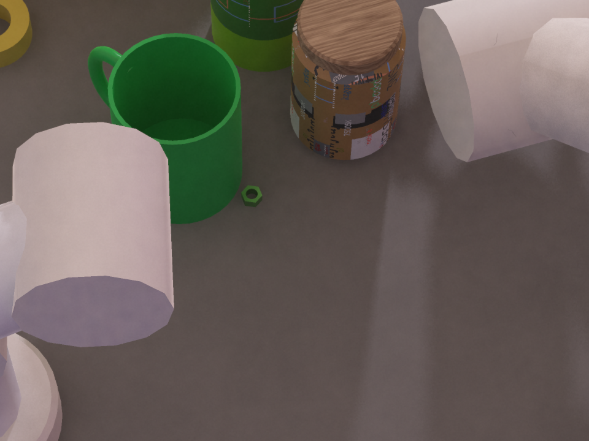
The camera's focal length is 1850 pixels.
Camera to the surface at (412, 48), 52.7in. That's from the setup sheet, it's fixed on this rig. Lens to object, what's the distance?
52.7in
